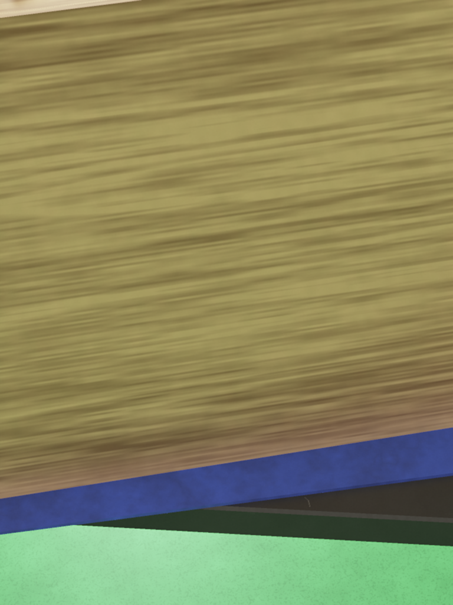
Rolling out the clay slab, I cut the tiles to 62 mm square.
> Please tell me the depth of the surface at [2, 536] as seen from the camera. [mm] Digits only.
1607
